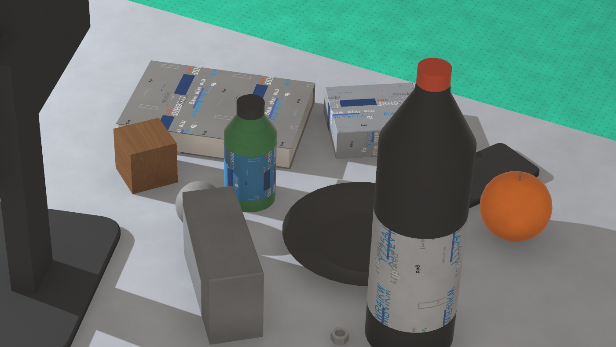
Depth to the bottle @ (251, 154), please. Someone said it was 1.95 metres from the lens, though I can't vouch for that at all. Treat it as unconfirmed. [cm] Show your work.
Physical size ≈ 5.6 cm
Edge pixels: (224, 153), (276, 153)
Size in pixels = 276 - 224 = 52 px
Focal length ≈ 1450 px
Distance from the camera = focal length × physical size / size in pixels = 1450 × 5.6 / 52 = 156.2 cm
